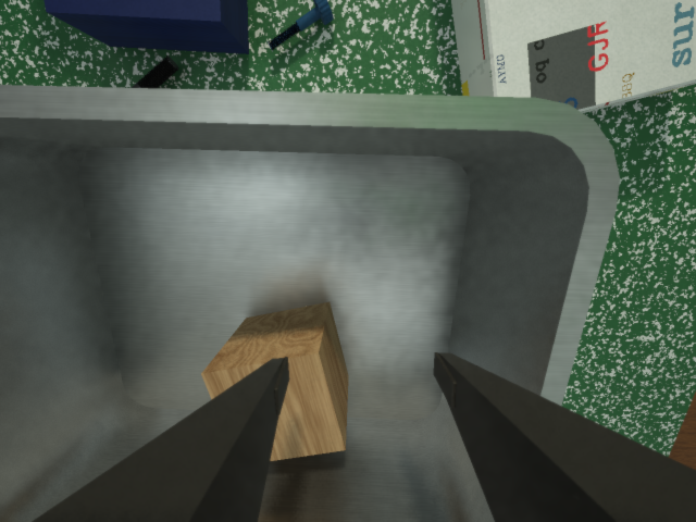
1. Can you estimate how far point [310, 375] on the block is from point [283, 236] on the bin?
Approximately 6.8 cm
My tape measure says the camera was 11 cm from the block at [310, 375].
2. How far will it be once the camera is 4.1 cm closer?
6.9 cm
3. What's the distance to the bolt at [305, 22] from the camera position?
Approximately 11.6 cm
